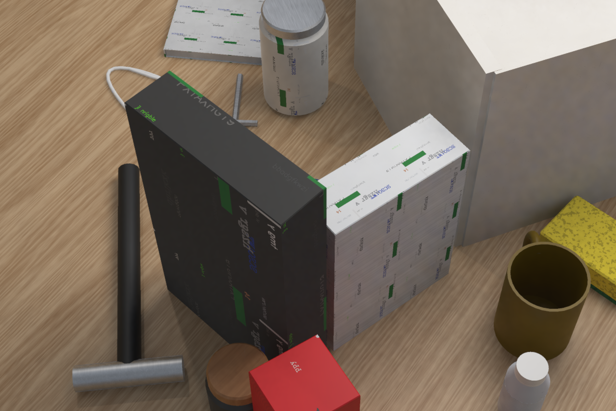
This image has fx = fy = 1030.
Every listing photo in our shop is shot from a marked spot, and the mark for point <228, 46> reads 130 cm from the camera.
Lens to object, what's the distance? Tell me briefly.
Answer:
According to the information above, 130 cm.
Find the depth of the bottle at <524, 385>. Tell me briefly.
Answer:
95.4 cm.
